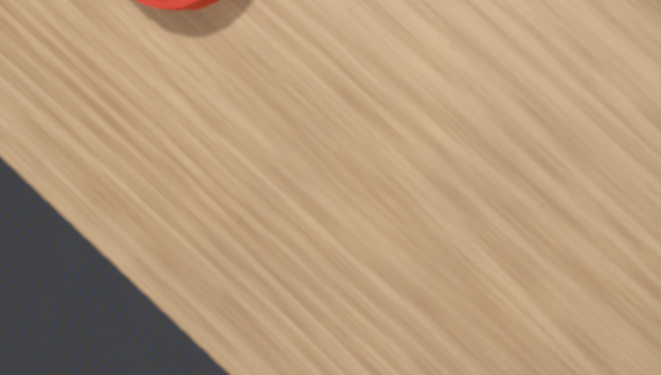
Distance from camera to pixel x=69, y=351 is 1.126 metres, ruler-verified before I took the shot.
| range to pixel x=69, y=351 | 1.126 metres |
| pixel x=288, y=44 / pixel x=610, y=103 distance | 0.099 metres |
